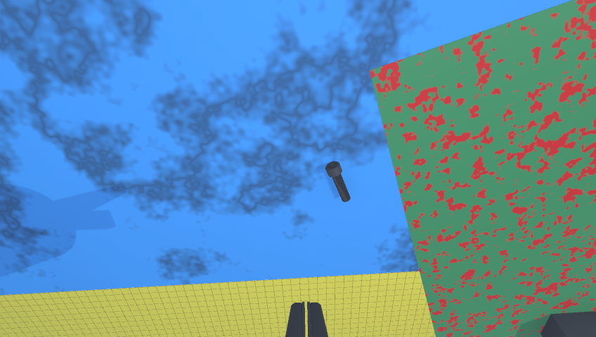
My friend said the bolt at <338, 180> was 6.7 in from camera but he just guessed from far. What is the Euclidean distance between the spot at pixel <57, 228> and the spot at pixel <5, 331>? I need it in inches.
72.2 in
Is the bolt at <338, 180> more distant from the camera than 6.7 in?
yes
